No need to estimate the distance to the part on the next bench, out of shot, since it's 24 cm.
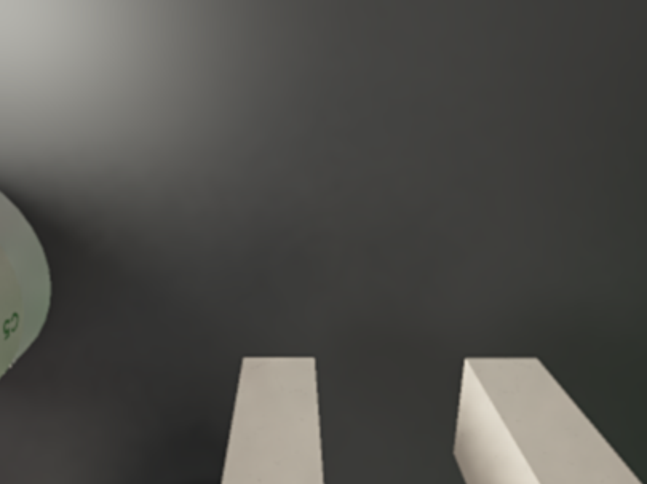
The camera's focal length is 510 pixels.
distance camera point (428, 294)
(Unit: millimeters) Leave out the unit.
143
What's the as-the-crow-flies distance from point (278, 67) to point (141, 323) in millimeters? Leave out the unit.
79
